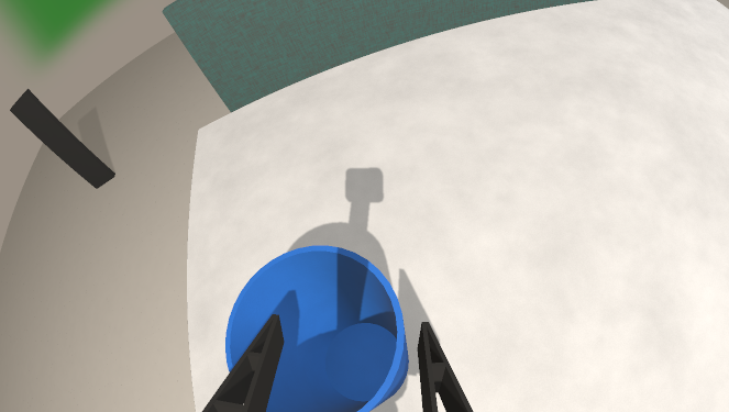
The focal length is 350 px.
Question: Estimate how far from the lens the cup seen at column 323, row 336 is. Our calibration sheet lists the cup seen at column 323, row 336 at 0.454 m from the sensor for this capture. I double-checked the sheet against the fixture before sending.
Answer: 0.454 m.

